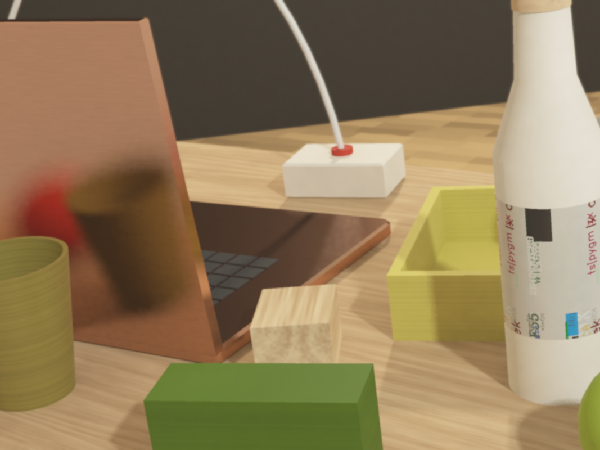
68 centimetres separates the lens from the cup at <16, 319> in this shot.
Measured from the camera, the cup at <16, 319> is 68 centimetres away.
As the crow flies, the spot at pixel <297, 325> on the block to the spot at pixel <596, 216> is 18 centimetres.
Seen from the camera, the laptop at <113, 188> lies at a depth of 71 centimetres.
